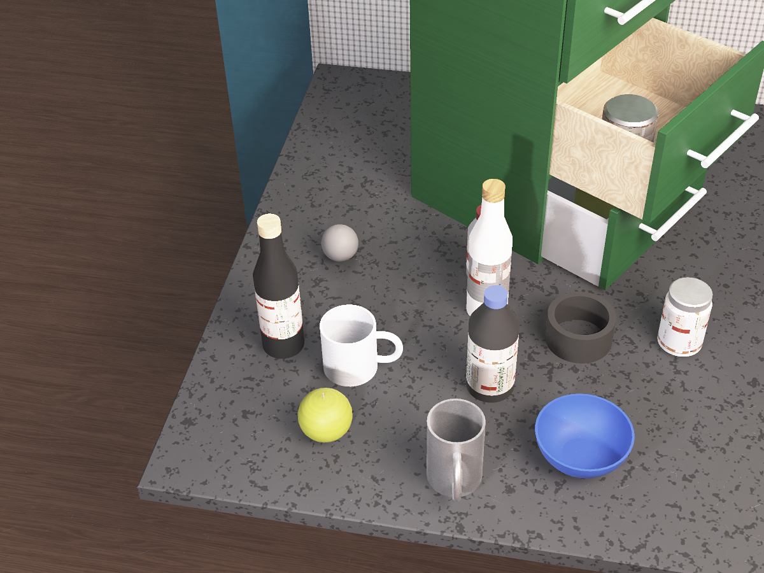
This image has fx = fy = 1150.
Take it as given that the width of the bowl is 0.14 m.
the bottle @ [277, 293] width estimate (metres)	0.07
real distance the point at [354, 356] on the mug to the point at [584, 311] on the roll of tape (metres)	0.4
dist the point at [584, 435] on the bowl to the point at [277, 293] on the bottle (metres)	0.51
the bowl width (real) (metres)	0.14
